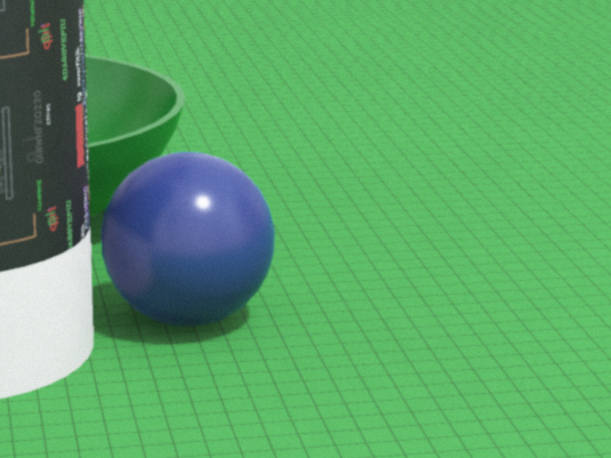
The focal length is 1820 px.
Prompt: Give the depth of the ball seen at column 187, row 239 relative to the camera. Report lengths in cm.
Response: The camera sees the ball seen at column 187, row 239 at a depth of 56.2 cm.

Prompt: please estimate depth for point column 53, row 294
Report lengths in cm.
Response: The camera depth at point column 53, row 294 is 54.3 cm.

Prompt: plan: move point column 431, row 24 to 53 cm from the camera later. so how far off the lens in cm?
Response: Seen from the camera, point column 431, row 24 lies at a depth of 101.5 cm.

